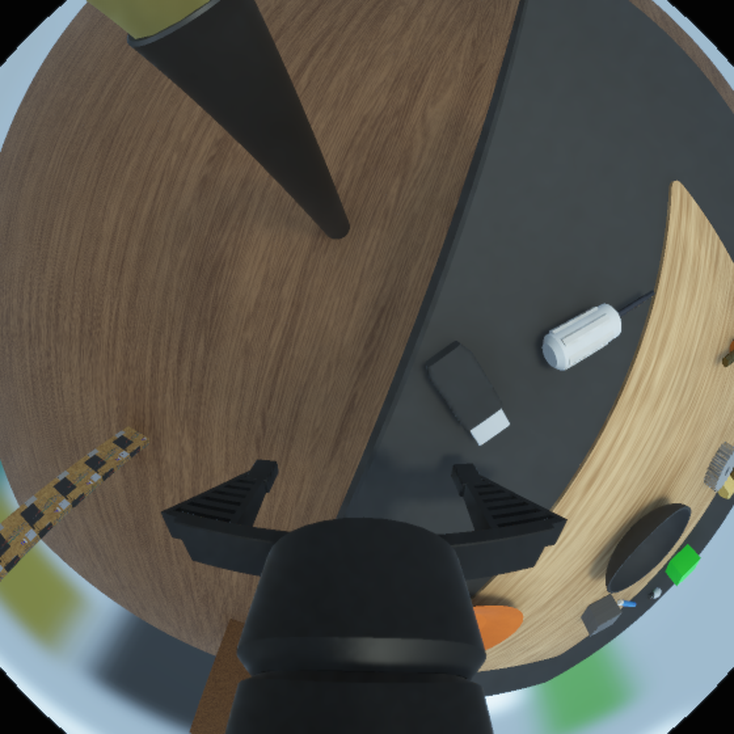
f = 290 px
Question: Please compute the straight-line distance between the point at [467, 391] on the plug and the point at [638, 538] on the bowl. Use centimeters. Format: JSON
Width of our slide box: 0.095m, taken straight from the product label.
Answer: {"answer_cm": 21.7}

